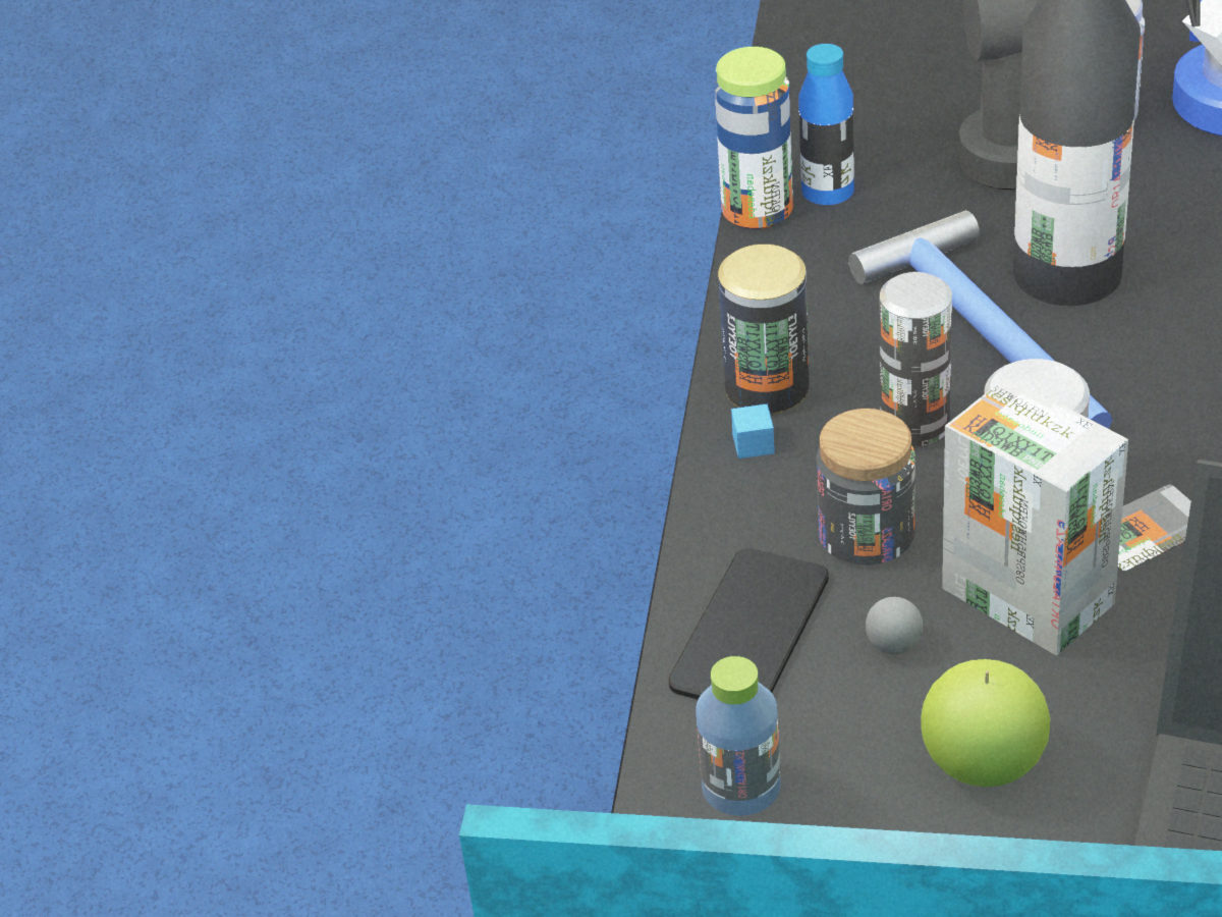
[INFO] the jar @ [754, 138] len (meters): 0.16
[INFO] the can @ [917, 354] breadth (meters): 0.05
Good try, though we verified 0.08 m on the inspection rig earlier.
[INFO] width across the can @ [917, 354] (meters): 0.08
